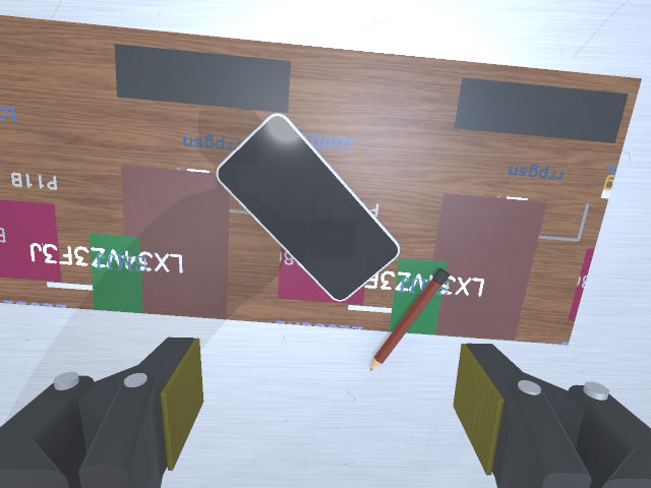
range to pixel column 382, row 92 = 29.1 centimetres.
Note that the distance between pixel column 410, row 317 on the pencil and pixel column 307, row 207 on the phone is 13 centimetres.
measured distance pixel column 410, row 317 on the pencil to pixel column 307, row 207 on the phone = 13 centimetres.
